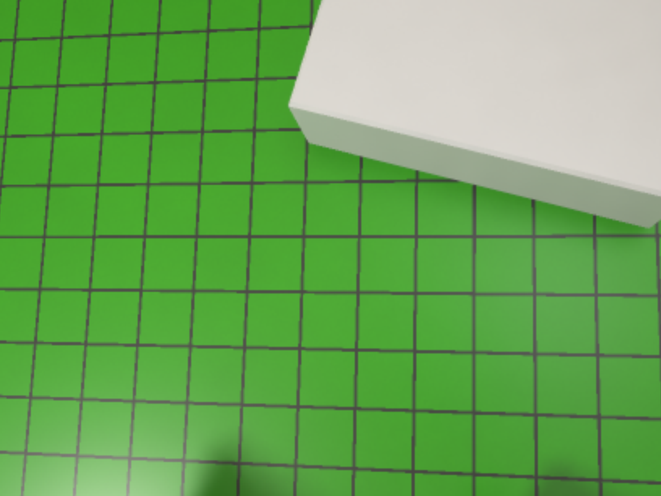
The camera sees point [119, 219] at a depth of 17 cm.
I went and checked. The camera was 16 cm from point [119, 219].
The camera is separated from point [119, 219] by 16 cm.
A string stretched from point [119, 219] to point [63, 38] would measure 5 cm.
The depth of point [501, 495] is 14 cm.
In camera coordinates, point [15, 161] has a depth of 17 cm.
